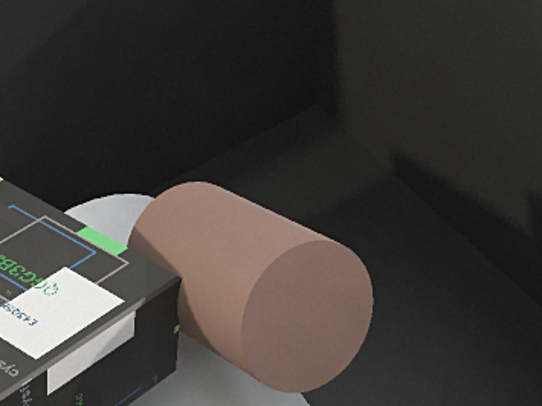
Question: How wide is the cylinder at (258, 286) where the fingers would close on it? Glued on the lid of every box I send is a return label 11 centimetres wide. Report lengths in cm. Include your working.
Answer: Depth: about 34.5 cm
Edge pixels: (214, 352), (281, 217)
Apparent size = sqrt((281 - 214)^2 + (352 - 217)^2) = 151 px
Focal length: about 1630 px
Actual size = depth * apparent size / focal length = 34.5 * 151 / 1630 = 3.2 cm
